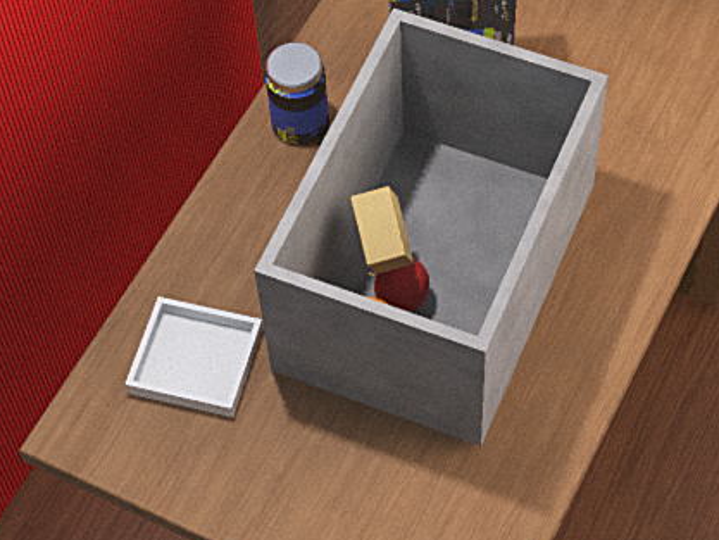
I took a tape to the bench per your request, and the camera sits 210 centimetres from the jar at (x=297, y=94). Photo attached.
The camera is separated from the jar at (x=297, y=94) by 210 centimetres.
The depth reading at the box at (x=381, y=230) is 196 centimetres.
